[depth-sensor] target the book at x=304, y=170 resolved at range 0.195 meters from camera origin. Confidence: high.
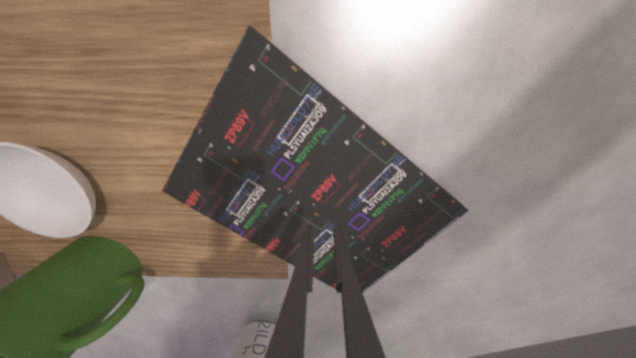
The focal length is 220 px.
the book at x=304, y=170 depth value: 0.195 meters
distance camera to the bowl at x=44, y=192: 0.217 meters
